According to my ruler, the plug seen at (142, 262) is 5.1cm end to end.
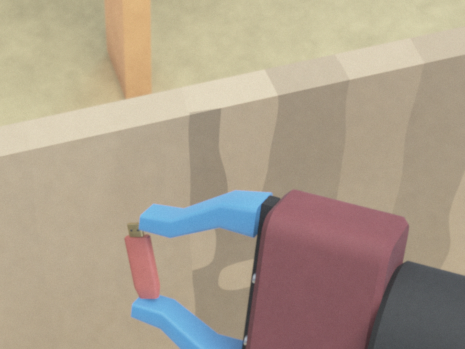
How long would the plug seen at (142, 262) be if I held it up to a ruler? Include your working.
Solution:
True size = 5.1 cm, as given
Answer: 5.1 cm
